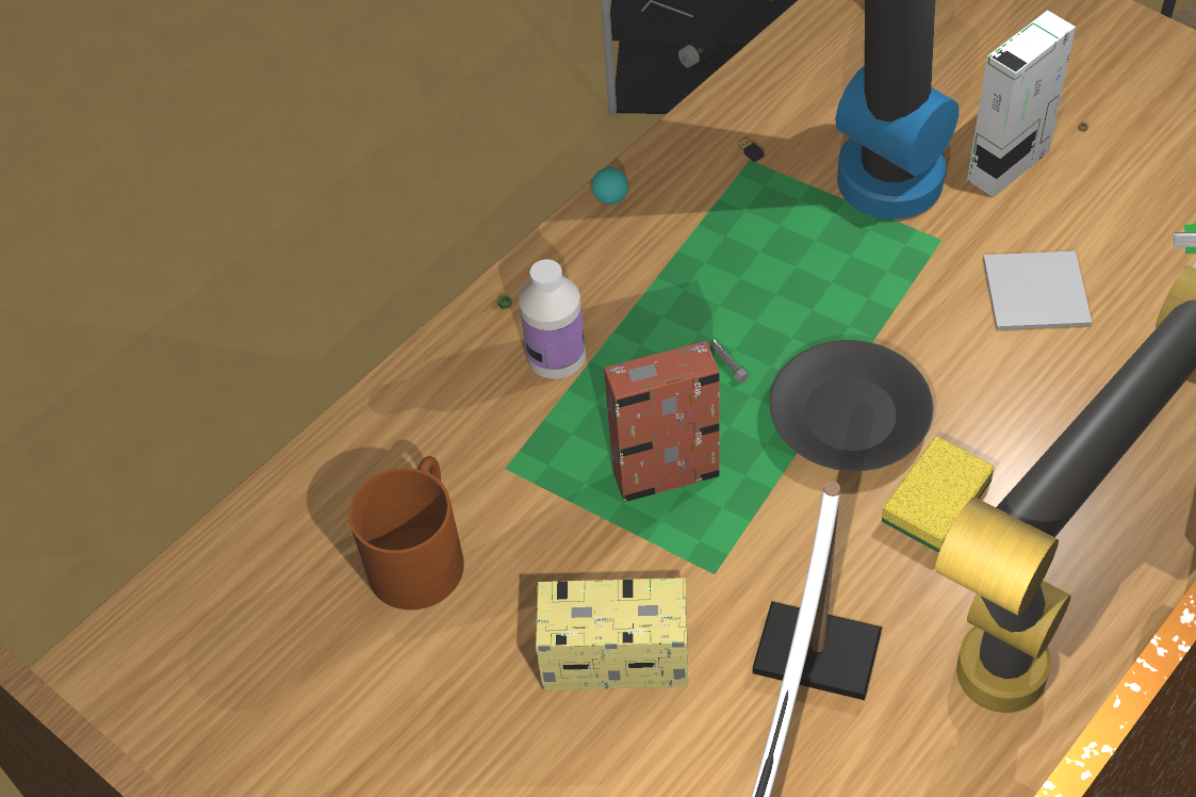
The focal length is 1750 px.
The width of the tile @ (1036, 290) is 0.3 feet.
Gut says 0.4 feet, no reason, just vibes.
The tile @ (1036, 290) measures 0.3 feet across.
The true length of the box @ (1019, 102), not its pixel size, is 0.6 feet.
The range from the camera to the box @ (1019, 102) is 5.8 feet.
